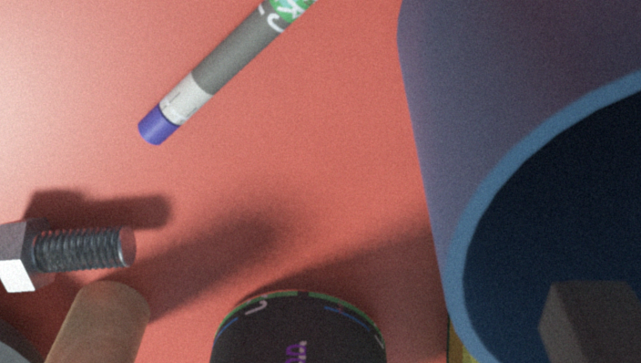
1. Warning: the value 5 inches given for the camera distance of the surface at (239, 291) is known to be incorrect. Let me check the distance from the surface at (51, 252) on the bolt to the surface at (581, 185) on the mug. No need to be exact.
Approximately 7 inches
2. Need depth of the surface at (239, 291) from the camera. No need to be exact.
Approximately 10 inches
